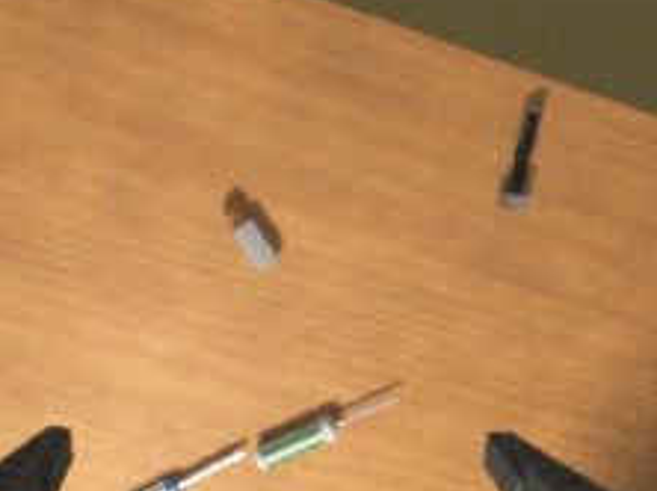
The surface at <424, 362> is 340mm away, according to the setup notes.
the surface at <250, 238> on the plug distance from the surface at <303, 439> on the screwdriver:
112mm.
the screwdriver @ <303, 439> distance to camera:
325mm.
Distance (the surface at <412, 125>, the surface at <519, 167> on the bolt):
54mm.
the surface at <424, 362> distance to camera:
340mm.
